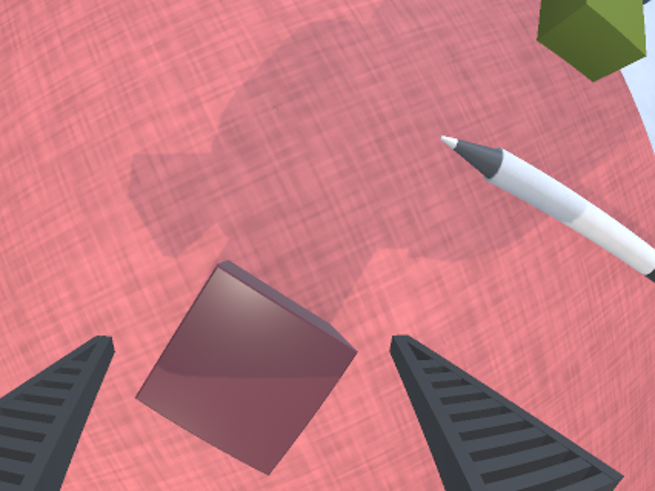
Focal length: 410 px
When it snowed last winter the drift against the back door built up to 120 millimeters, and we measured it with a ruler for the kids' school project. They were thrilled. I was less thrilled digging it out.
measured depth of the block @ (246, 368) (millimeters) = 97
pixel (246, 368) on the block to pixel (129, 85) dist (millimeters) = 109
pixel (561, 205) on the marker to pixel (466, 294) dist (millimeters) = 53
